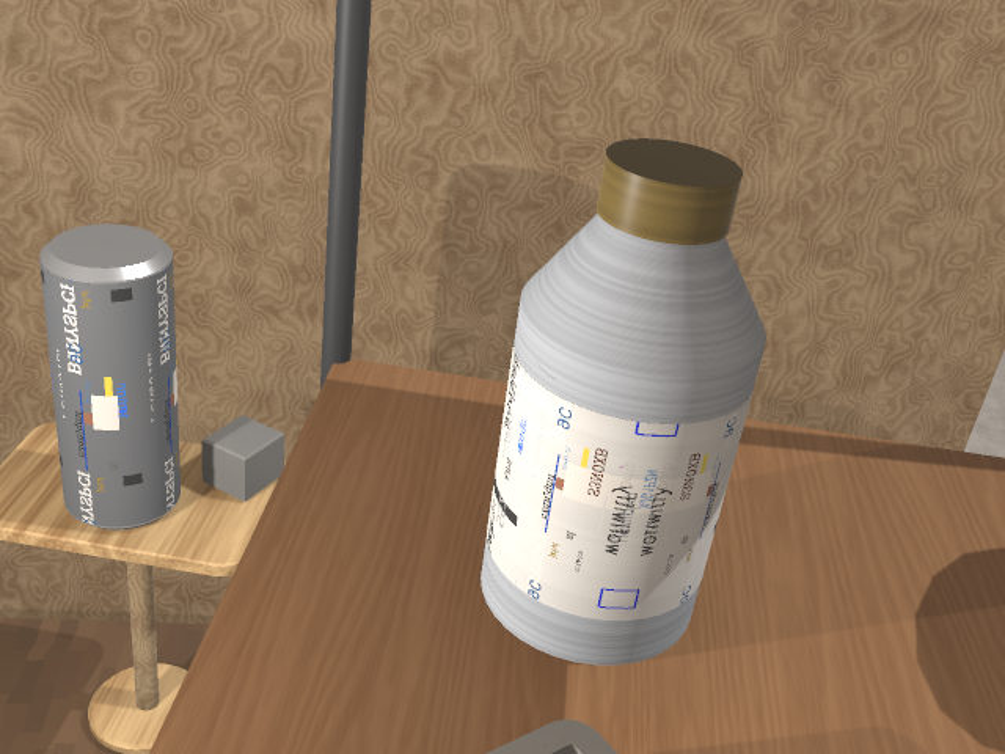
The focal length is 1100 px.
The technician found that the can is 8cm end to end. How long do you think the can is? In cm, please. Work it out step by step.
Actual span = 8.0 cm (your figure)
So the length is 8.0 cm.
